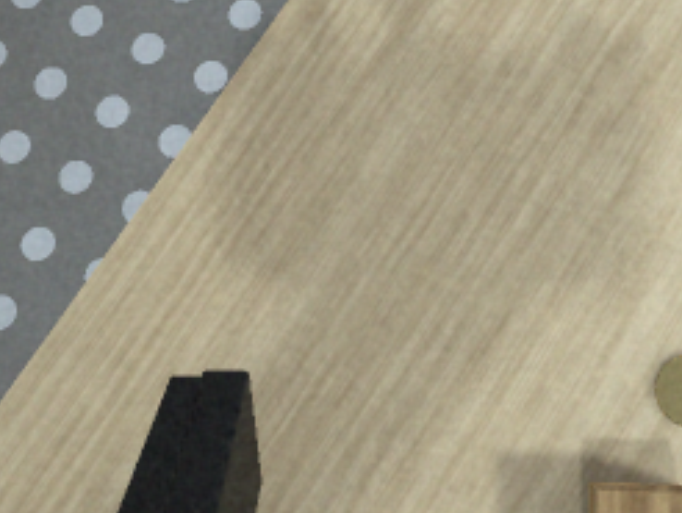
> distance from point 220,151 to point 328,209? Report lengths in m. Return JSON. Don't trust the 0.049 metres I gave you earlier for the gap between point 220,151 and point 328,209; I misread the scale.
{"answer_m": 0.044}
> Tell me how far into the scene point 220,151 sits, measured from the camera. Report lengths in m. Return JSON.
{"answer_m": 0.375}
